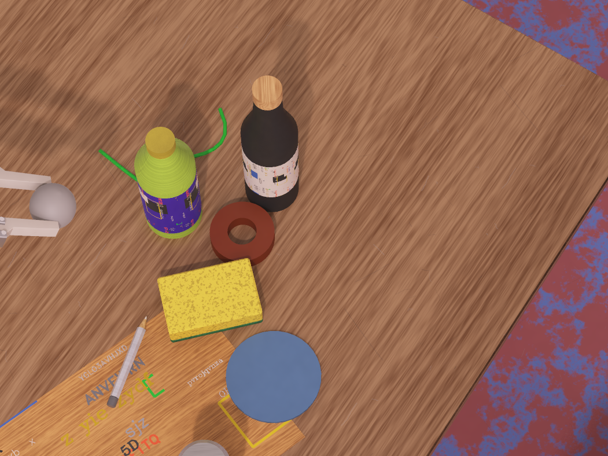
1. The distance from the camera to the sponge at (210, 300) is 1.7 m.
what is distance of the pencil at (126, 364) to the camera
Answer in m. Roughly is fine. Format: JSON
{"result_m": 1.7}
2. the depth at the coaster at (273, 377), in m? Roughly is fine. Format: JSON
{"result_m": 1.7}
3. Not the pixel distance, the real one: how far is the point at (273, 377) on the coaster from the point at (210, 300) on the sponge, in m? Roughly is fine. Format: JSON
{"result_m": 0.1}
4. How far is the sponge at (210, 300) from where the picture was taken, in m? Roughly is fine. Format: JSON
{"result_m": 1.7}
